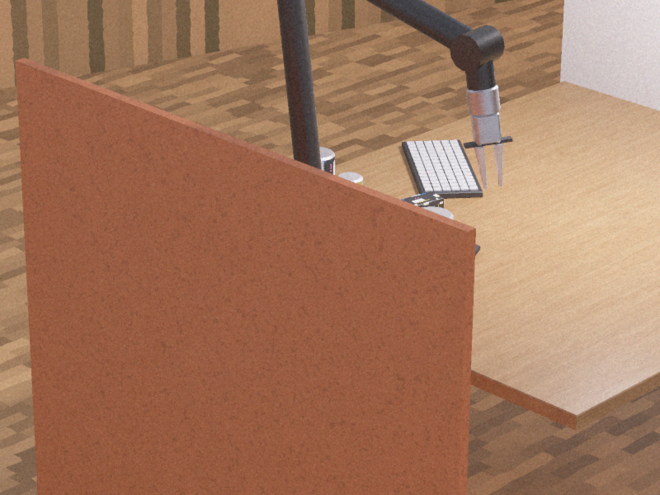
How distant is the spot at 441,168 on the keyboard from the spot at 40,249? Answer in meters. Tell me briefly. About 0.97 m.
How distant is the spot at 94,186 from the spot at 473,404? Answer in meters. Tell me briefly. That's roughly 1.48 m.
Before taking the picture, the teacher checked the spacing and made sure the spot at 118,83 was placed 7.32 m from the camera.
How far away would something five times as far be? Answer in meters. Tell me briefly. That comes to 36.6 m.
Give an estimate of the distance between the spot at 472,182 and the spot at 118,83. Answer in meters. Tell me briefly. It comes to 2.72 m.
